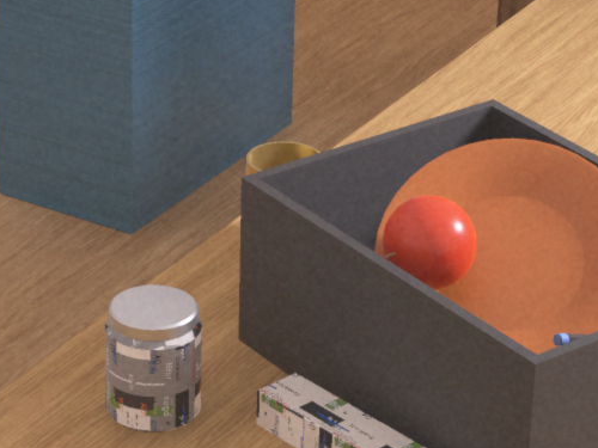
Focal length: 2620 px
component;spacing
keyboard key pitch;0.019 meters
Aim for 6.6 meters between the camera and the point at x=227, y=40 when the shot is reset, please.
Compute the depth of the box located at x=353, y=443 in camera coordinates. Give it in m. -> 2.22 meters
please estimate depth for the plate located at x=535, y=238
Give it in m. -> 2.33 meters
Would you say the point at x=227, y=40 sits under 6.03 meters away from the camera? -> yes
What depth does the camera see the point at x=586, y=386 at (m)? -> 2.14 meters
